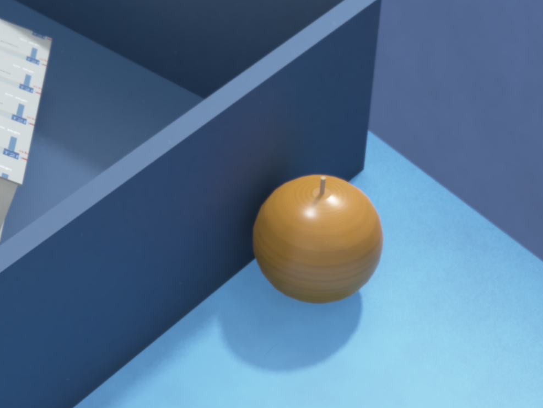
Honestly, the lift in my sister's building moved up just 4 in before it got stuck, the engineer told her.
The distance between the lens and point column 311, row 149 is 38 in.
